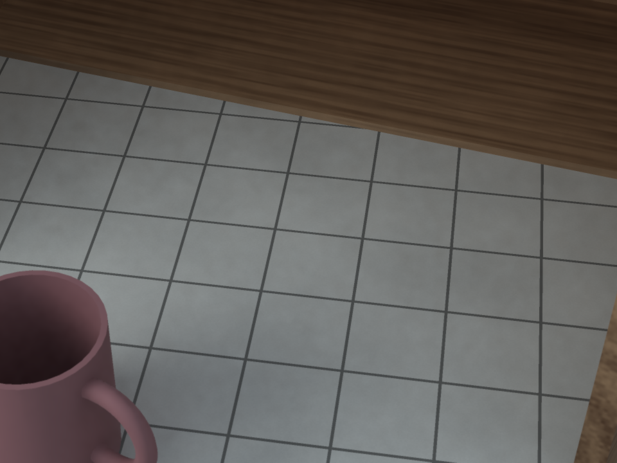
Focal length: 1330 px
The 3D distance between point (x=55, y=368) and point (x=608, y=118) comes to 0.39 m.
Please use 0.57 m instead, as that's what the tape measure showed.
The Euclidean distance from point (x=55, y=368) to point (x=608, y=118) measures 0.57 m.
